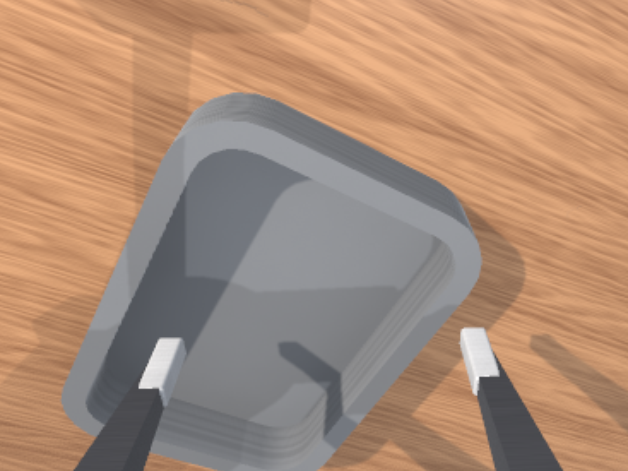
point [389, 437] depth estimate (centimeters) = 23.6
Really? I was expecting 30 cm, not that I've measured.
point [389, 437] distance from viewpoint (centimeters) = 23.6
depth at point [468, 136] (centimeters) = 15.2
